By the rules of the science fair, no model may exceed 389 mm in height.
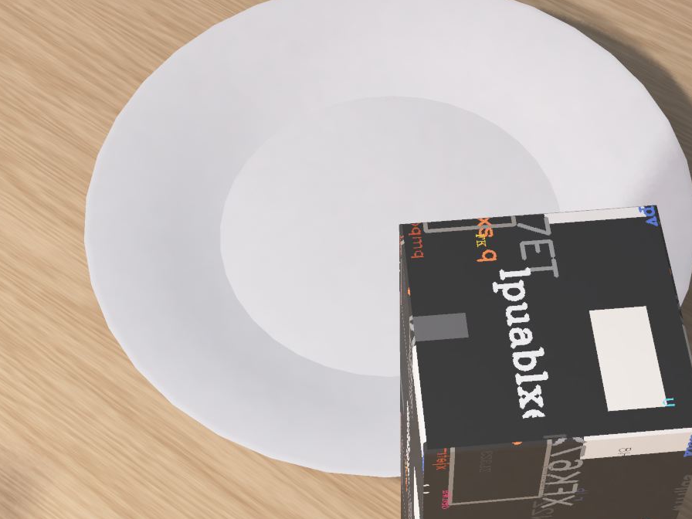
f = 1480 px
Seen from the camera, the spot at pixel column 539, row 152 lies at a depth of 661 mm.
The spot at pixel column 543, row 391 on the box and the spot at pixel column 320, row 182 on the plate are 300 mm apart.
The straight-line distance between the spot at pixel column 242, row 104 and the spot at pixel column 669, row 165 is 194 mm.
